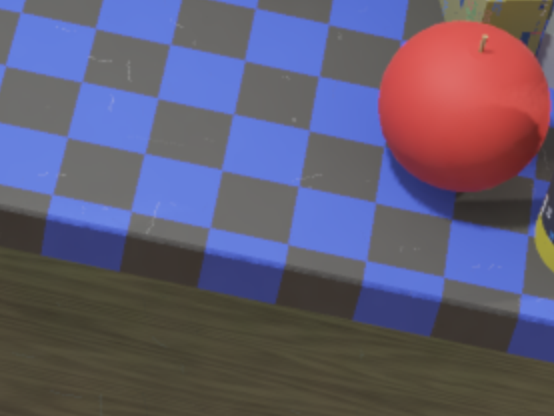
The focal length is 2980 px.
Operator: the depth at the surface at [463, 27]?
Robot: Measured from the camera, the surface at [463, 27] is 1.42m away.
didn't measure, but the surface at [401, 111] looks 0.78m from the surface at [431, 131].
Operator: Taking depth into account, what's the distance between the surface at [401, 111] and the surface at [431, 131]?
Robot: The direct distance between the surface at [401, 111] and the surface at [431, 131] works out to 0.02m.
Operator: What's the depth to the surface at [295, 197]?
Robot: The depth of the surface at [295, 197] is 1.43m.
